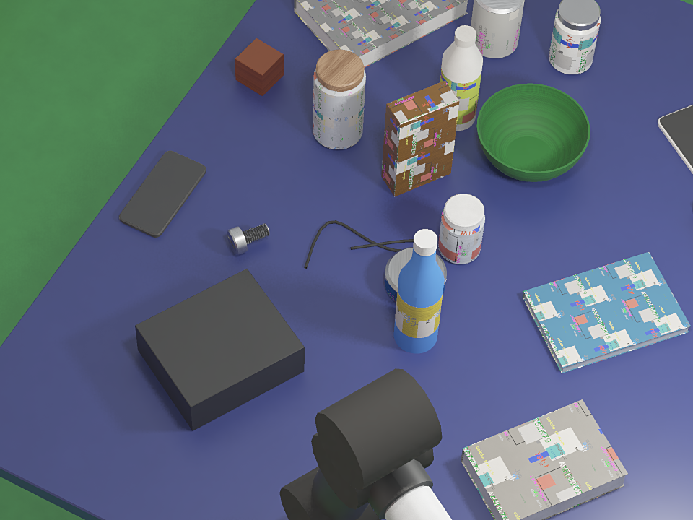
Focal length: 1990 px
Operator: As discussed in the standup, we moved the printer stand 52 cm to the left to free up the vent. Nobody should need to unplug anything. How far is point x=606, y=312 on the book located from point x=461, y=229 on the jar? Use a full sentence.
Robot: From point x=606, y=312 on the book to point x=461, y=229 on the jar it is 23 cm.
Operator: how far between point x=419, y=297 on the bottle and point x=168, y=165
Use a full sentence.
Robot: The distance from point x=419, y=297 on the bottle to point x=168, y=165 is 48 cm.
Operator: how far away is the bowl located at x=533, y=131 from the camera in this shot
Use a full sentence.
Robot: Along the camera's viewing axis, the bowl located at x=533, y=131 is 292 cm out.
